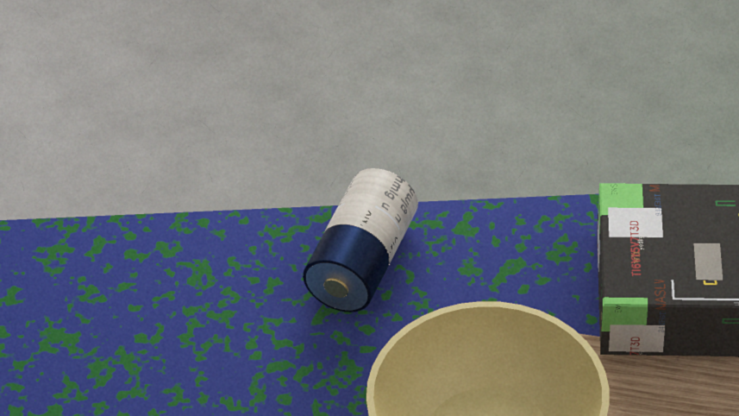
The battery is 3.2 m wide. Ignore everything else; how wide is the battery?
That 3.2 m doesn't fit this picture. I'd estimate 3.2 centimeters.

